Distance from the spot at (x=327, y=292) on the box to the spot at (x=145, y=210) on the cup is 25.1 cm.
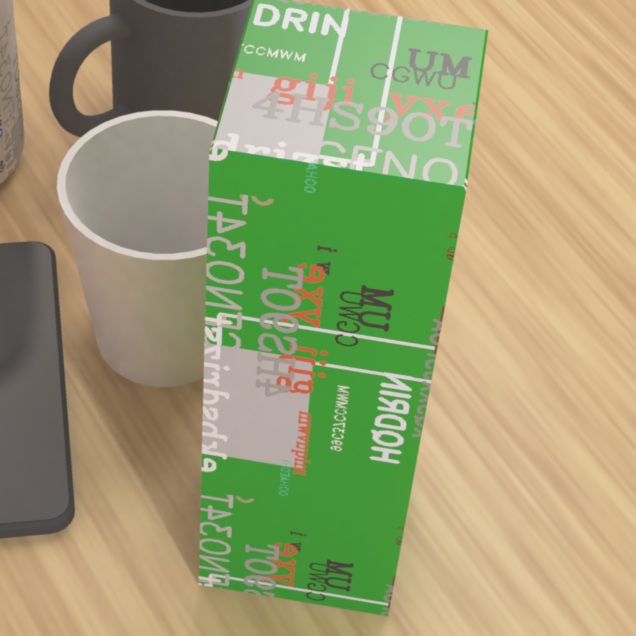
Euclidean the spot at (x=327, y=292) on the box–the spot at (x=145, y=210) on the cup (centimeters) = 25.1
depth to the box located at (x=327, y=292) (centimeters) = 60.1
